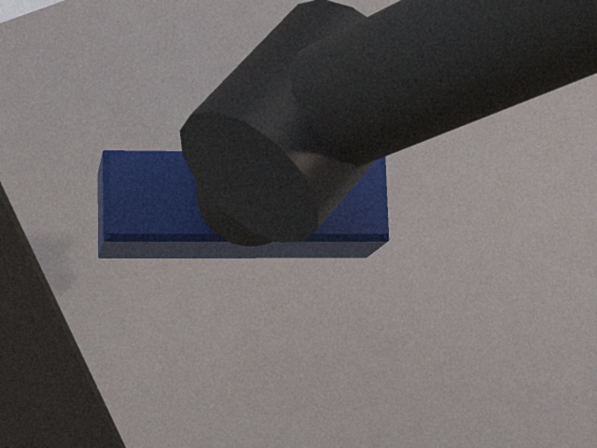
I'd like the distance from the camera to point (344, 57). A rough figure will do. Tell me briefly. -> Roughly 50 centimetres from the viewpoint.
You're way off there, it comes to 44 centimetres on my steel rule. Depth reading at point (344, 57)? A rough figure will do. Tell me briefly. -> It's 44 centimetres away.
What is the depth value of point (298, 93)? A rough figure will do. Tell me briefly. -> The camera is 45 centimetres from point (298, 93).
